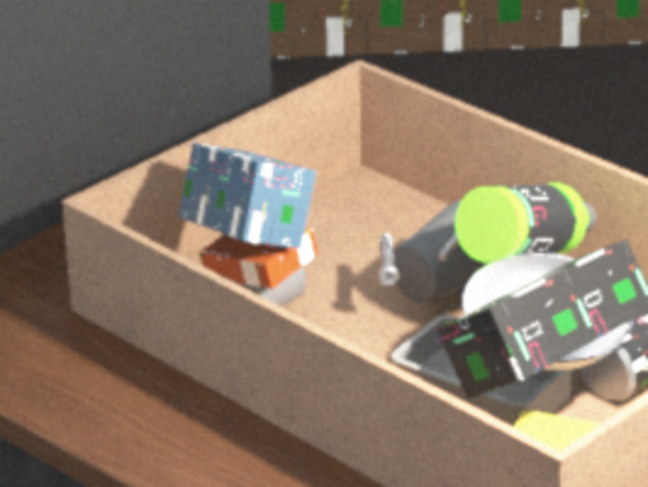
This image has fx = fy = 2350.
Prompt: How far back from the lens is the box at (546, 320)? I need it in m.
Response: around 1.92 metres

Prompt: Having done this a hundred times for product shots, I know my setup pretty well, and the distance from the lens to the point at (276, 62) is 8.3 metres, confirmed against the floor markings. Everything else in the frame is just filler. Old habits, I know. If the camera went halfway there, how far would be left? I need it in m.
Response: 4.15 metres

